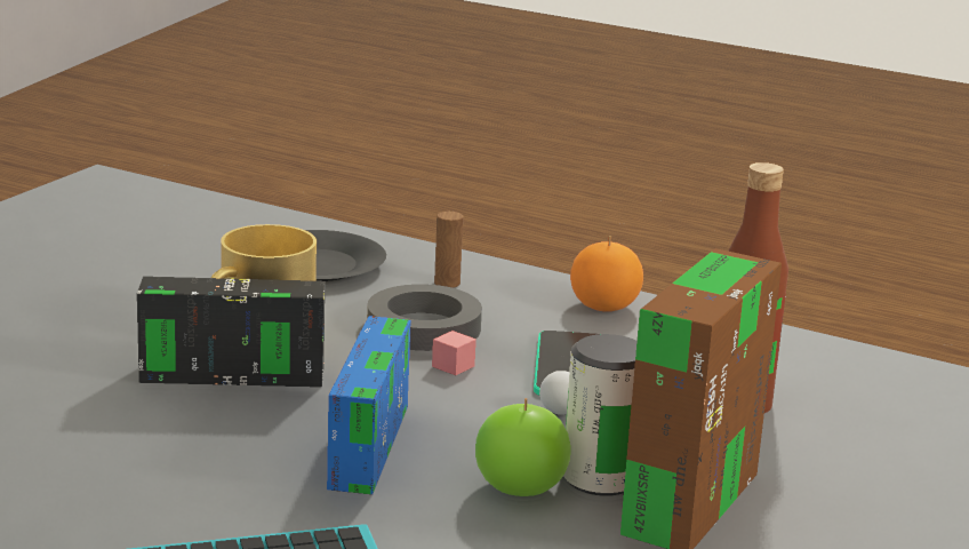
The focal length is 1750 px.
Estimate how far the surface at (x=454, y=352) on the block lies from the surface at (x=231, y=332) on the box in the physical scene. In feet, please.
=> 0.7 ft.
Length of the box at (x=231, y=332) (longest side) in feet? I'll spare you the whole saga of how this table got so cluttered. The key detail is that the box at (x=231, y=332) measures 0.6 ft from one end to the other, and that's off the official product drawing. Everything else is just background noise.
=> 0.6 ft.
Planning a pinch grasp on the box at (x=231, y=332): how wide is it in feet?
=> 0.3 ft.
